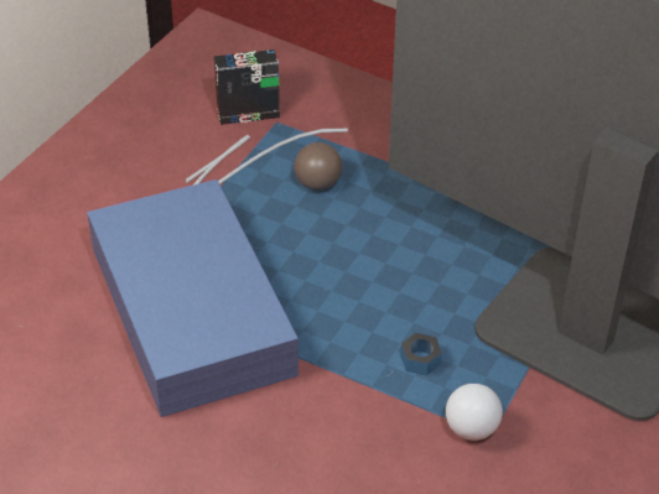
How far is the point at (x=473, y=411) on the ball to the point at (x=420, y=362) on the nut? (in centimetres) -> 11 centimetres.
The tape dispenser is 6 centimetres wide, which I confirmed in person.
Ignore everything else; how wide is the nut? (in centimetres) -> 4 centimetres.
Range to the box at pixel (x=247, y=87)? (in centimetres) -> 174 centimetres.
